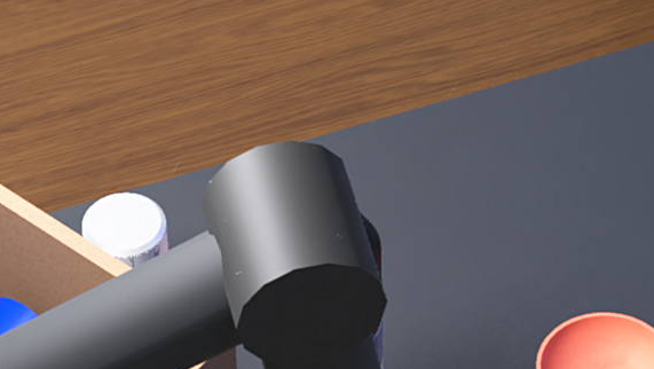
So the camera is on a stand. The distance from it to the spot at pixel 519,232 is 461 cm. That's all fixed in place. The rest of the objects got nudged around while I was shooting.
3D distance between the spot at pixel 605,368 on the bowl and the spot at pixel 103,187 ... 174 cm
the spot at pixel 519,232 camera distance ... 461 cm
